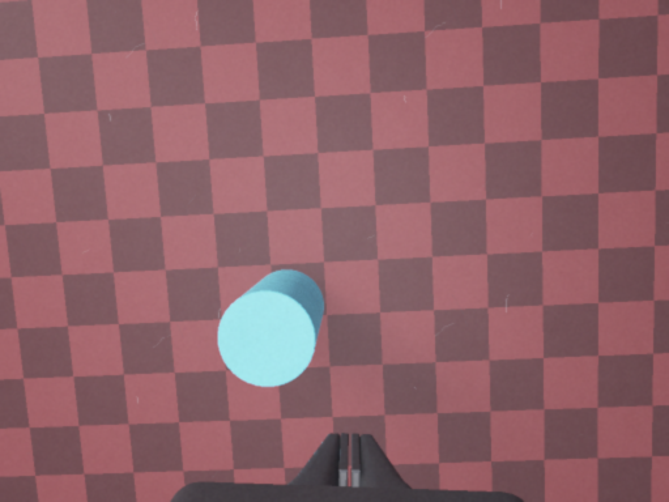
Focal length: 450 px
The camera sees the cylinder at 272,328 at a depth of 24.6 centimeters.
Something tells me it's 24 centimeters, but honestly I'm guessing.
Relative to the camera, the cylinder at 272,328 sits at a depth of 24.6 centimeters.
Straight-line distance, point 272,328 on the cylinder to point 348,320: 9.7 centimeters.
